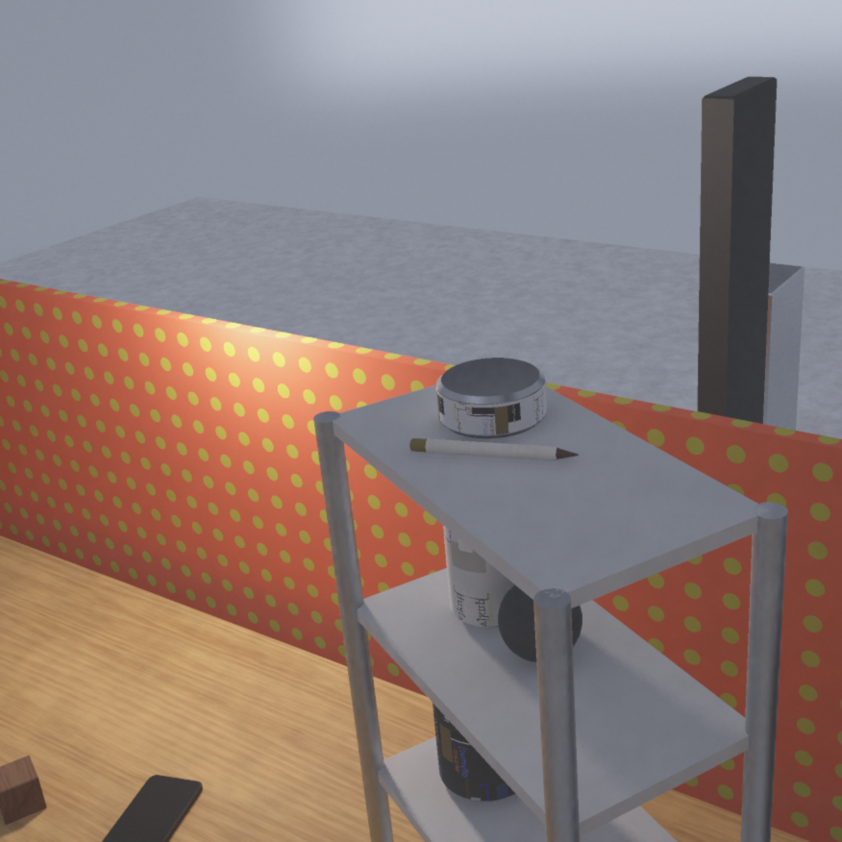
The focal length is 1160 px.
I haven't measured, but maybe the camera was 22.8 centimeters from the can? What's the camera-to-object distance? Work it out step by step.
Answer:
Physical span ≈ 8.2 cm
Edges: (437, 397), (545, 397)
Span in pixels = 545 - 437 = 108 px
Distance from the camera = focal length × physical span / span in pixels = 1160 × 8.2 / 108 = 88.1 cm
